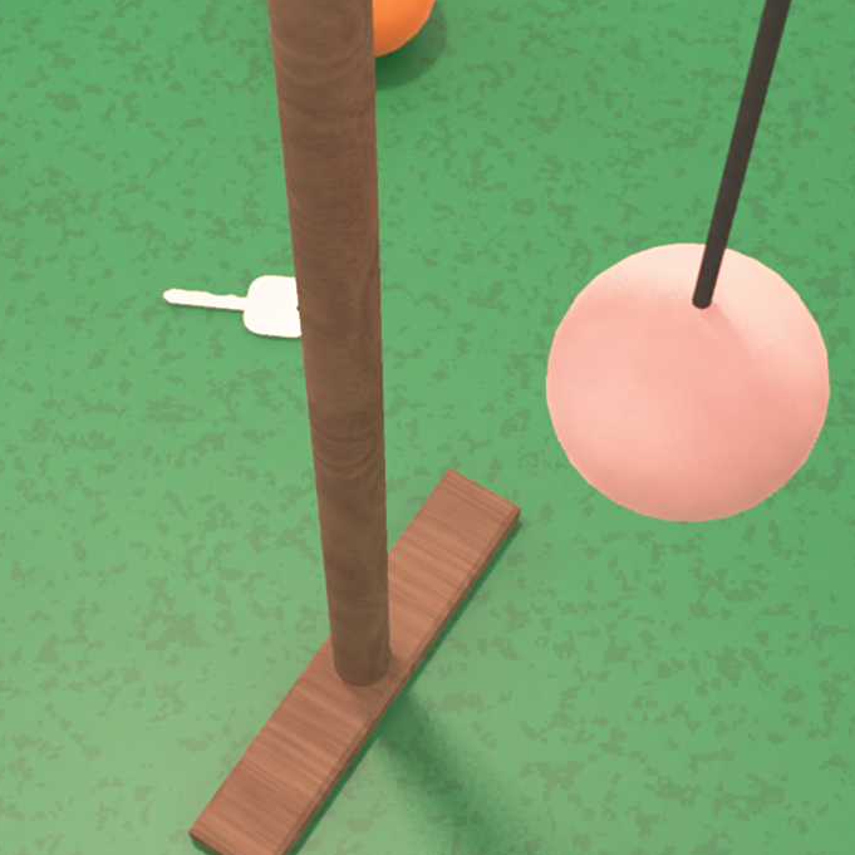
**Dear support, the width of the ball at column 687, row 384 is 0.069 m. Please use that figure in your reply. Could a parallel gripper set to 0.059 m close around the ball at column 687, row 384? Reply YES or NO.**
NO

